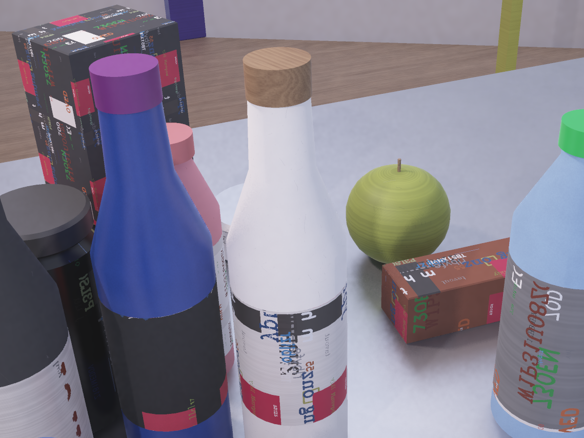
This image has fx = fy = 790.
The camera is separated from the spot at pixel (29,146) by 263 centimetres.
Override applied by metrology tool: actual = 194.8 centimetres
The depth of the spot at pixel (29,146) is 194.8 centimetres.
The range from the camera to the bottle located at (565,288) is 29 centimetres.
